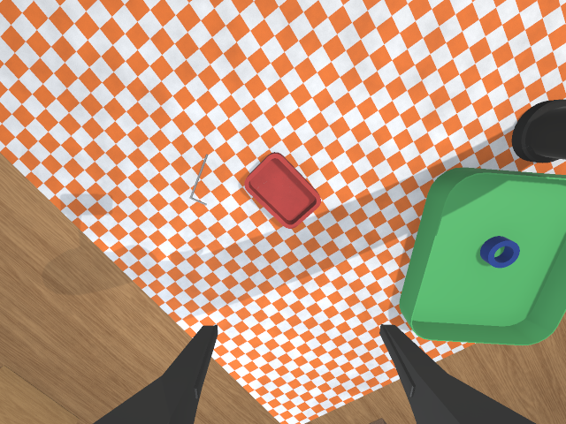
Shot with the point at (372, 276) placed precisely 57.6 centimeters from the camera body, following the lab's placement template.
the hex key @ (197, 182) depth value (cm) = 50.3
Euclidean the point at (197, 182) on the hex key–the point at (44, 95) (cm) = 29.8
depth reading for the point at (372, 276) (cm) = 57.6
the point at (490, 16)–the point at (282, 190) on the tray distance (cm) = 44.6
